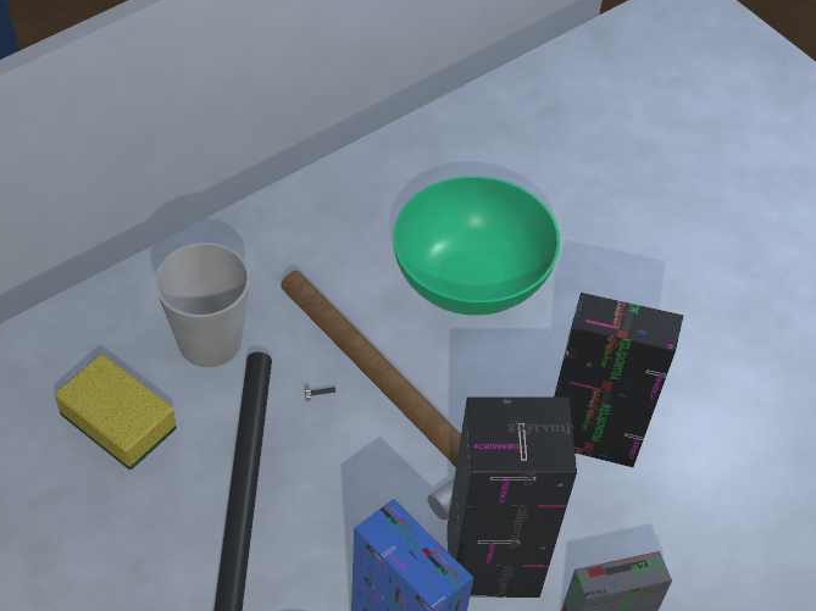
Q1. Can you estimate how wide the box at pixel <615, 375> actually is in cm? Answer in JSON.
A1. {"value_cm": 8.5}

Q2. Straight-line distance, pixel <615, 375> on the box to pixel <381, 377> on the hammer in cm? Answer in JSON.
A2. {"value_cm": 23.4}

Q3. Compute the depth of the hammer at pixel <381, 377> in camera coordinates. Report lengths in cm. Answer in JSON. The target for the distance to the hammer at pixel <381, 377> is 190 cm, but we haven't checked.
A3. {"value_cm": 131.3}

